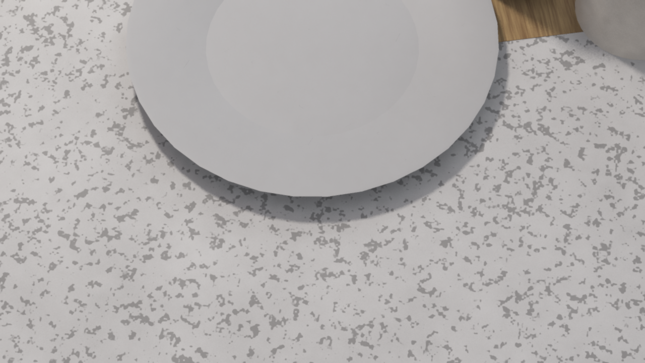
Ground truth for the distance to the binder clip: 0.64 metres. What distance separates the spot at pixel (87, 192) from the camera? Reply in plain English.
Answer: 1.23 metres.
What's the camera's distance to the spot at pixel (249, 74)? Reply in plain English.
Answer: Looks like 1.27 metres.
